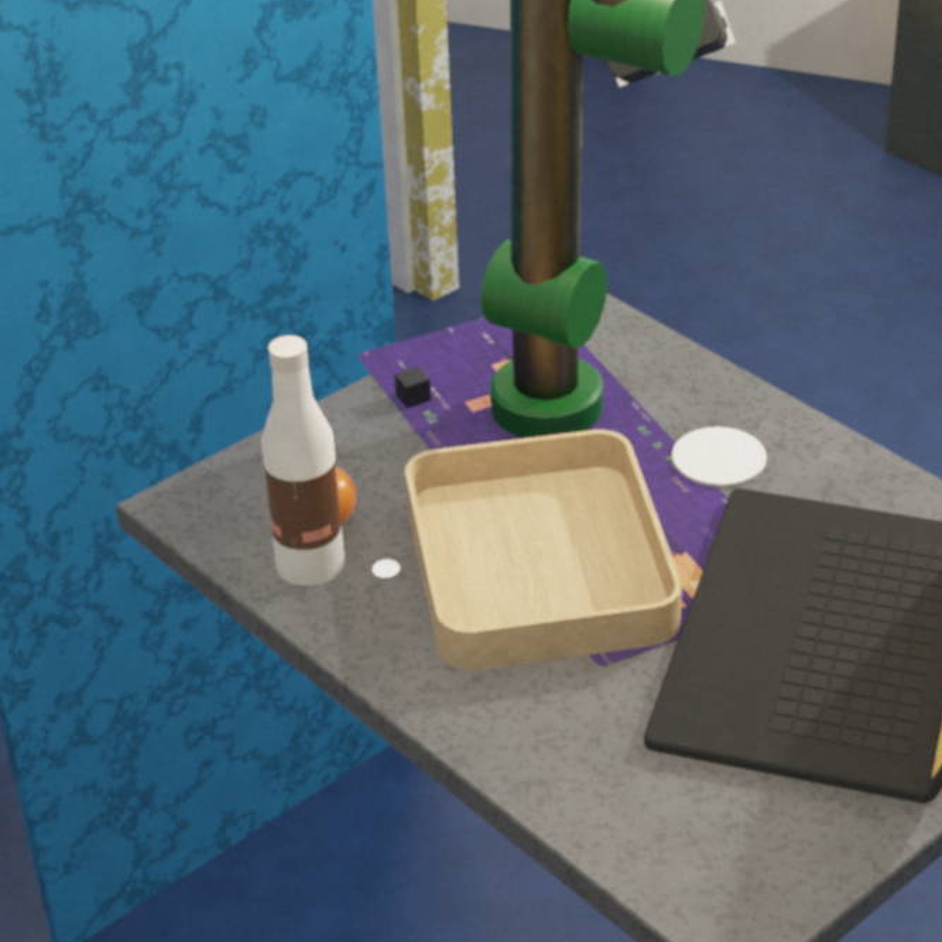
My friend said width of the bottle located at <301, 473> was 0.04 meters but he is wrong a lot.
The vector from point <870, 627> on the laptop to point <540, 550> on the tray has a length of 0.3 meters.
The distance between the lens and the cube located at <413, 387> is 2.04 meters.
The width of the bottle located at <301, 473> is 0.06 meters.
